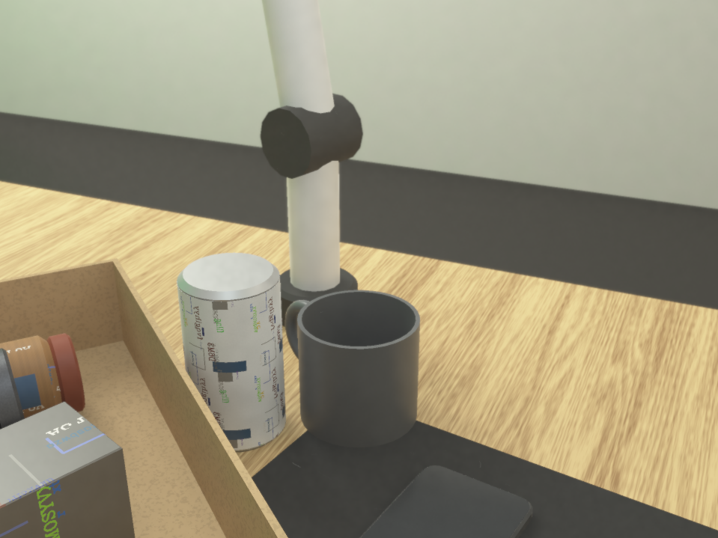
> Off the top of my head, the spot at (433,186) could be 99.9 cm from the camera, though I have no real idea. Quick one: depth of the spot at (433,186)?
290.2 cm
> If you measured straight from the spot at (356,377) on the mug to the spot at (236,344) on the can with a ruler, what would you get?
8.2 cm
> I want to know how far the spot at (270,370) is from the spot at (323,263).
16.7 cm
